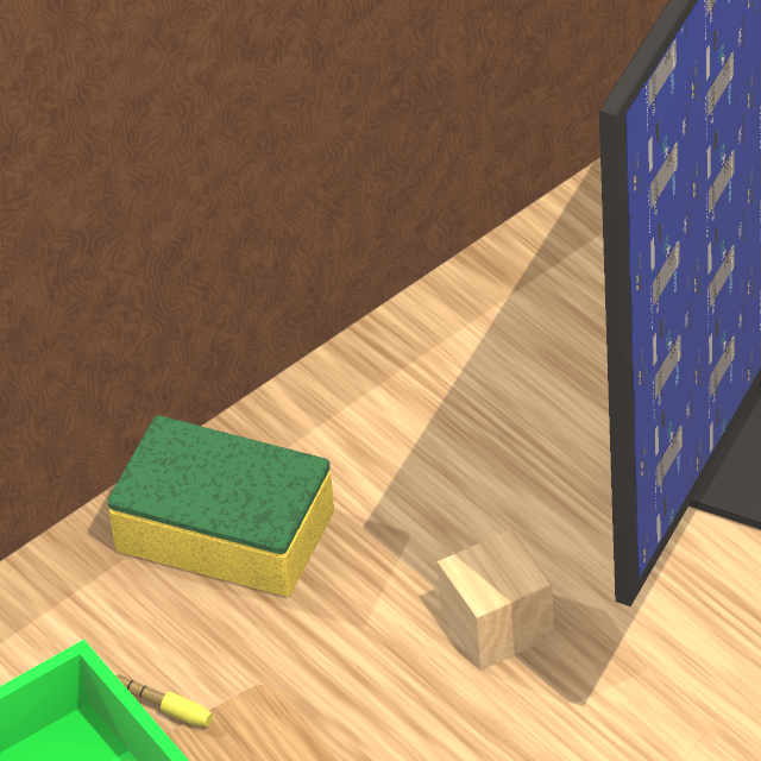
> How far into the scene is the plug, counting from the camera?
7.5 feet.
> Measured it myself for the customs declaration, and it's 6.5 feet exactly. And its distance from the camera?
6.5 feet.
